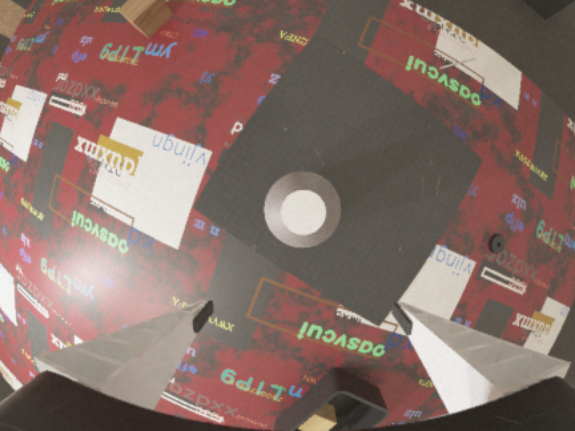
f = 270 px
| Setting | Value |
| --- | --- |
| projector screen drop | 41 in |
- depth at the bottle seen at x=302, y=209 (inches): 7.1
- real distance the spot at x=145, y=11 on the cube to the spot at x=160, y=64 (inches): 3.4
